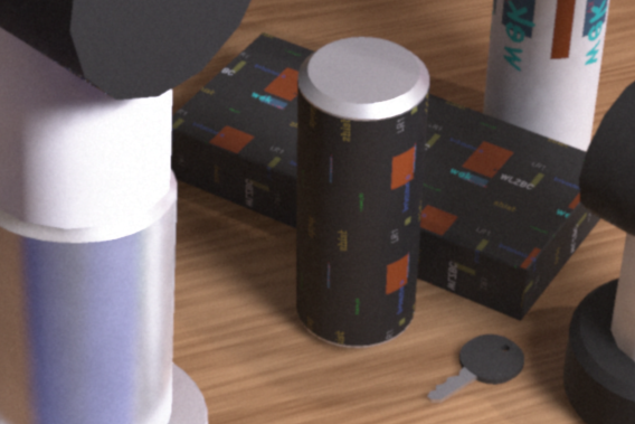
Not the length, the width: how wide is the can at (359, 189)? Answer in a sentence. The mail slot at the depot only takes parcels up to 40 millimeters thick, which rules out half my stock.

For the can at (359, 189), the width is 52 millimeters.

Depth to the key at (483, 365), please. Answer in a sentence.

The z-distance from the camera to the key at (483, 365) is 853 millimeters.

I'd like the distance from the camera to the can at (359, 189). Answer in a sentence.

The distance between the lens and the can at (359, 189) is 798 millimeters.

